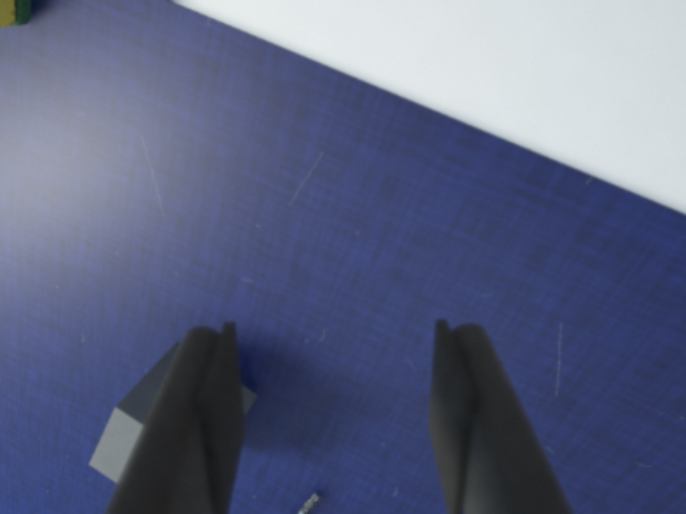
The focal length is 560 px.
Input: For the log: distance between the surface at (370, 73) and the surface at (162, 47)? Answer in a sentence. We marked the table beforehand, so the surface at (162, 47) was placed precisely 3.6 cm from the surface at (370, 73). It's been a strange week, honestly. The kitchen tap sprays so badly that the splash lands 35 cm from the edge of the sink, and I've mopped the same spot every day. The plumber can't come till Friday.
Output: The straight-line distance between the surface at (370, 73) and the surface at (162, 47) is 3.6 cm.
